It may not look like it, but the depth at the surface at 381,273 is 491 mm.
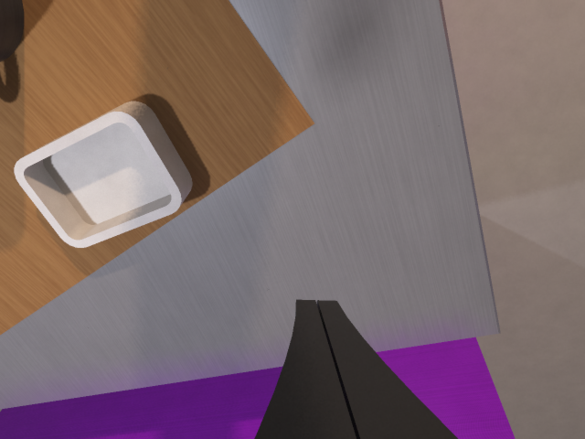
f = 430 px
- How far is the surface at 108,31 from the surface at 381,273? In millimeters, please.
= 375
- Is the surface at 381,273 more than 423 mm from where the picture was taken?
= Yep.
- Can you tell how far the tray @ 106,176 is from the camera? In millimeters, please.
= 455
